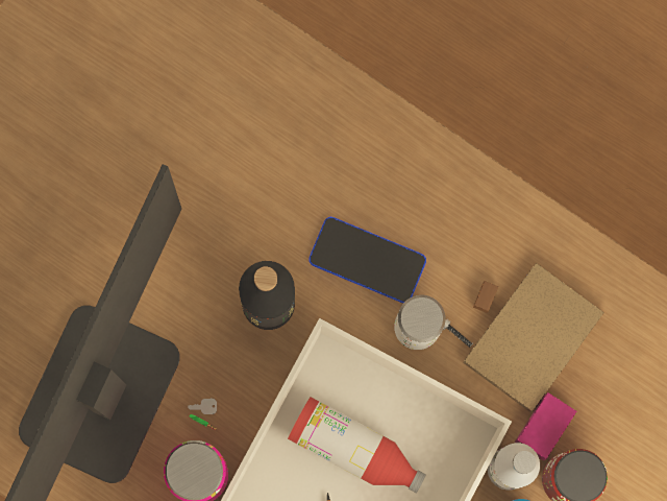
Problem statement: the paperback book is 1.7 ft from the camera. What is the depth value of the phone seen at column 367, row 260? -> 10.6 ft
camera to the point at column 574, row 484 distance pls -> 10 ft
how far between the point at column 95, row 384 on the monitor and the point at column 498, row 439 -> 1.9 ft
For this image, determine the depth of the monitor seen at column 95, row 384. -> 9.6 ft
